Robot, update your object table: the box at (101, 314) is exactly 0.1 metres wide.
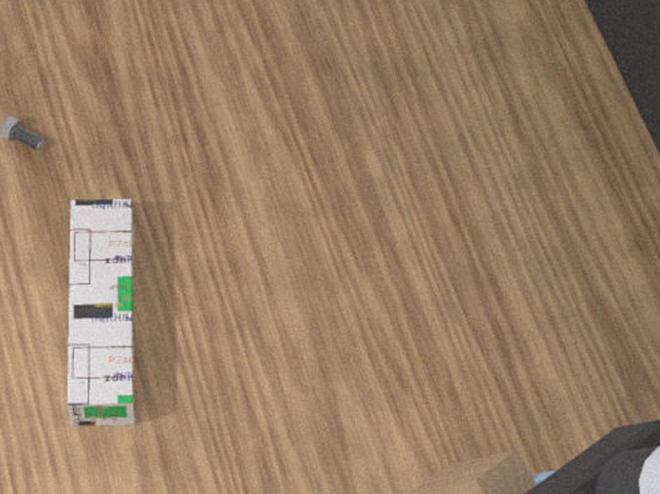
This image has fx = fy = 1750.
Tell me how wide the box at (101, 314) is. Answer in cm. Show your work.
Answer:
Real size = 10.0 cm (as stated)
Answer: 10.0 cm
